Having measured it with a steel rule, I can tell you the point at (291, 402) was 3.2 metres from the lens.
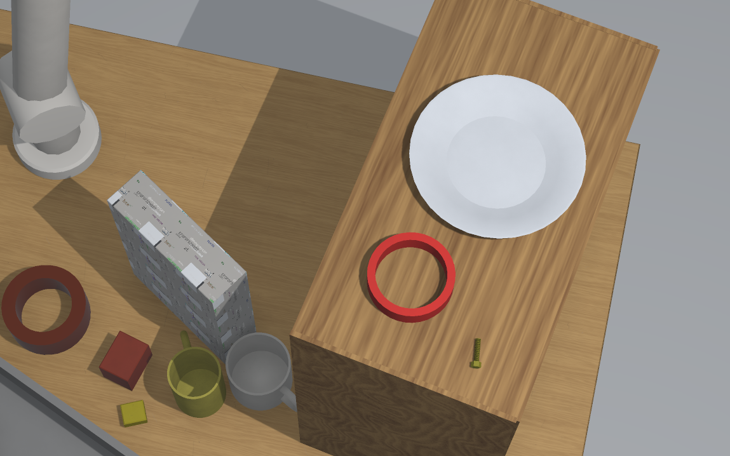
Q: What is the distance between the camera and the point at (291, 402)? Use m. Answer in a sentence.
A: The point at (291, 402) has a depth from the camera of 3.2 metres.
